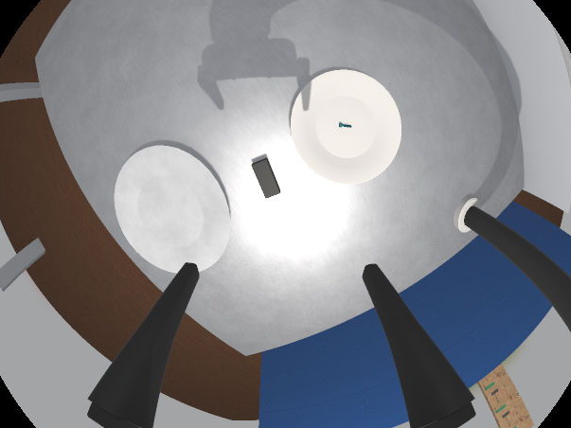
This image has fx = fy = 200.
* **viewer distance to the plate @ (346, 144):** 29.9 centimeters
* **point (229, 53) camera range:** 23.9 centimeters
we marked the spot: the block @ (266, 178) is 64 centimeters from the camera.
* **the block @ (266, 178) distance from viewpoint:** 64 centimeters
